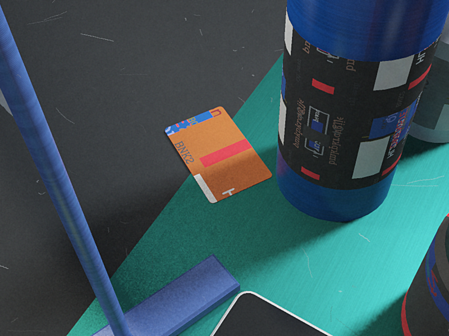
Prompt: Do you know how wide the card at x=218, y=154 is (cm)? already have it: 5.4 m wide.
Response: It looks closer to 5.4 centimeters, so I'd double-check that 5.4 m.

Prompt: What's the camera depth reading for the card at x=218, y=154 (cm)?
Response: about 46.9 centimeters

